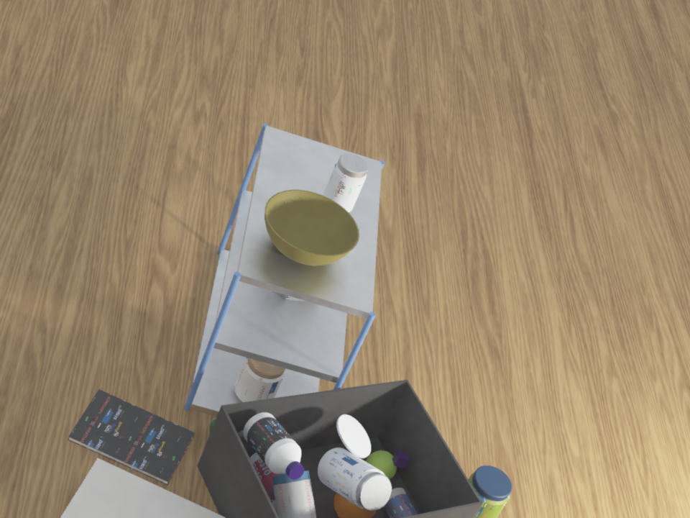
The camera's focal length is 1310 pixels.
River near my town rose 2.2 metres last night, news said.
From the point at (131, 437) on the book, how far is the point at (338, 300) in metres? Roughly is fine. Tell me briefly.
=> Roughly 0.5 metres.
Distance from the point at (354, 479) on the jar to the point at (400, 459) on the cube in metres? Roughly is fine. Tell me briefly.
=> Around 0.2 metres, point to point.
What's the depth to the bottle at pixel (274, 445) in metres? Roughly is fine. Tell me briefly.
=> Roughly 2.3 metres from the viewpoint.
